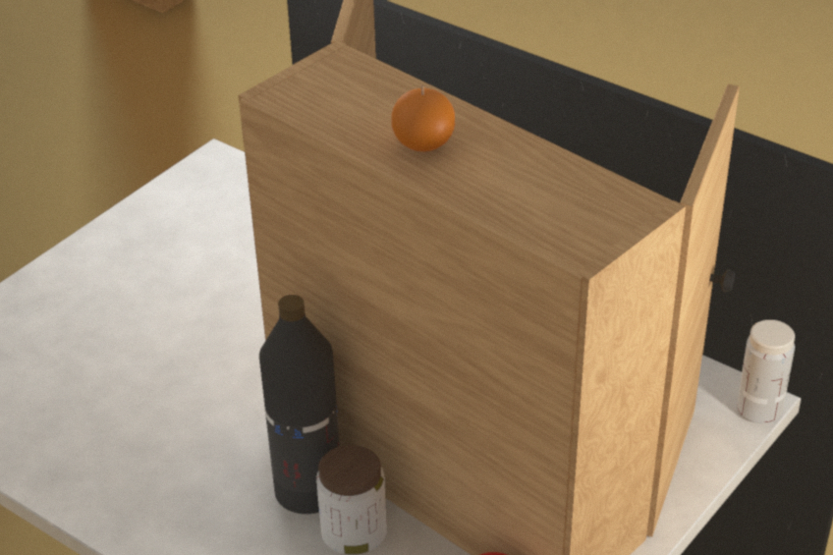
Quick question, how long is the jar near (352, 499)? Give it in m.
0.14

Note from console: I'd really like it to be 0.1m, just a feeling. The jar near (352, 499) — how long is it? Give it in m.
0.14

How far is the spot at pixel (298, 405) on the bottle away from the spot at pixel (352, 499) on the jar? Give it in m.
0.13

